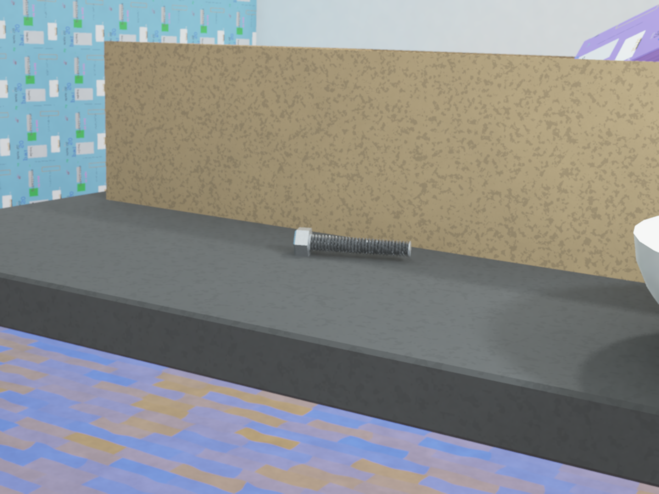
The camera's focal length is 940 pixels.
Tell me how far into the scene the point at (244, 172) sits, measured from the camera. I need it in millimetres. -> 655
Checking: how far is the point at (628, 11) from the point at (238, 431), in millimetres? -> 2100
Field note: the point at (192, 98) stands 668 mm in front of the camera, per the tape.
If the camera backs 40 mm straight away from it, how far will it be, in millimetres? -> 708
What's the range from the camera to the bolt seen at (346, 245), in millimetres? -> 553
